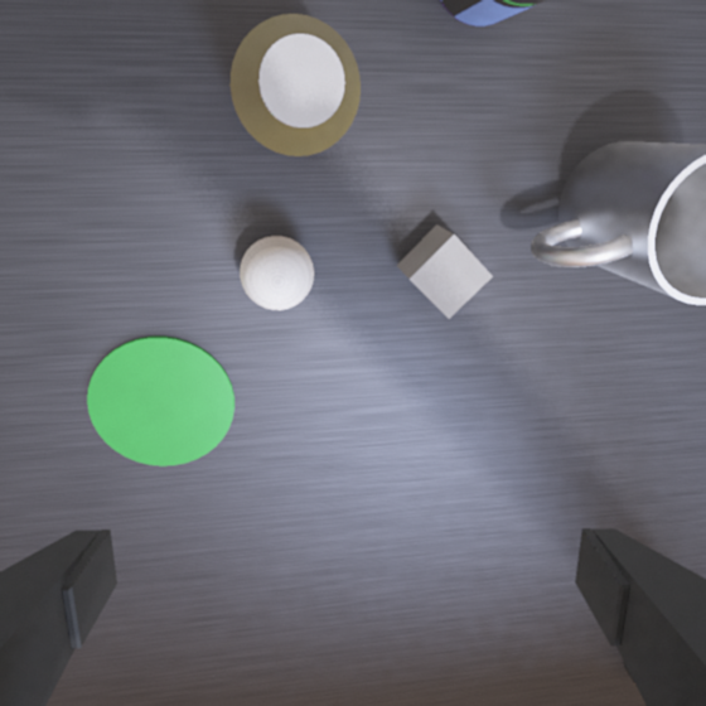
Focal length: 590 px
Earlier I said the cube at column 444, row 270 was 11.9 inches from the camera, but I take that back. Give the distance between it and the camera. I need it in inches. 12.8 inches.
